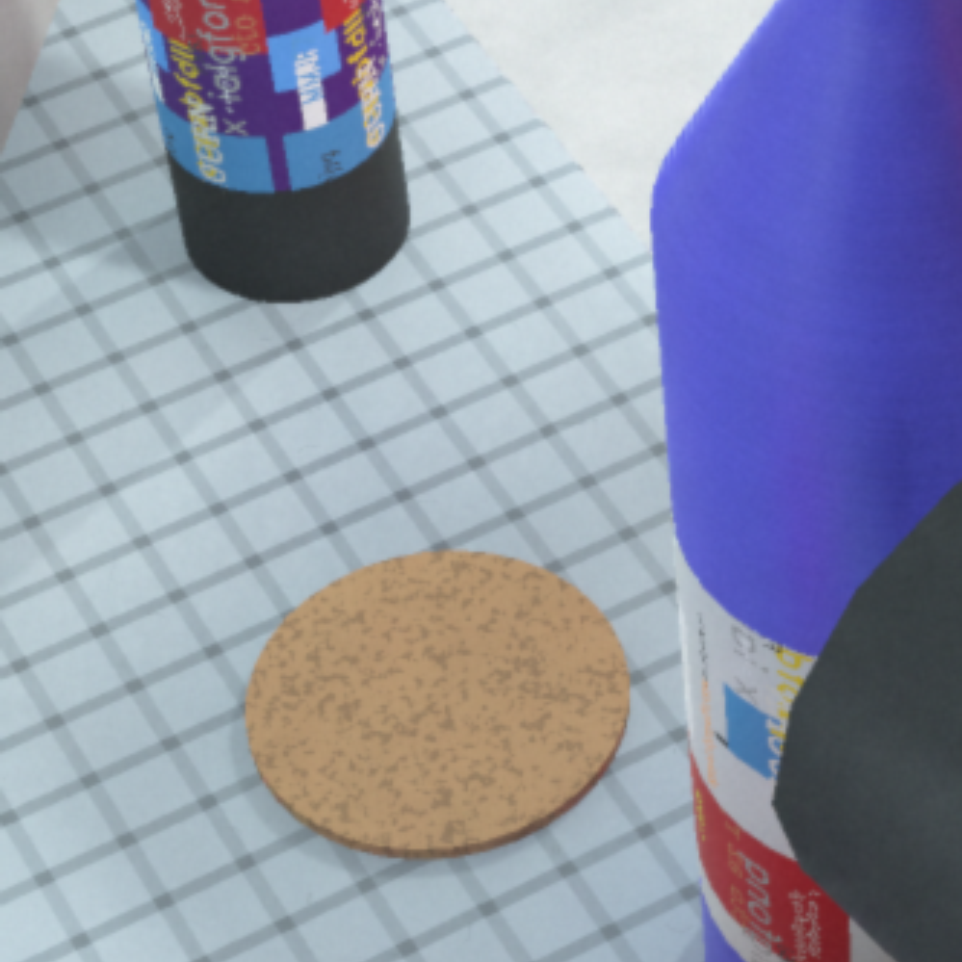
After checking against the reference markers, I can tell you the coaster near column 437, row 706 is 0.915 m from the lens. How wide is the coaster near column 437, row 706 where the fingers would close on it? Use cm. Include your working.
Distance from the camera ≈ 91.5 cm (your figure)
Endpoints: (246, 719), (629, 690)
Size in pixels = √((629 - 246)² + (719 - 690)²) = 384 px
Focal length ≈ 3900 px
True size = distance from the camera · size in pixels / focal length = 91.5 · 384 / 3900 = 9.0 cm
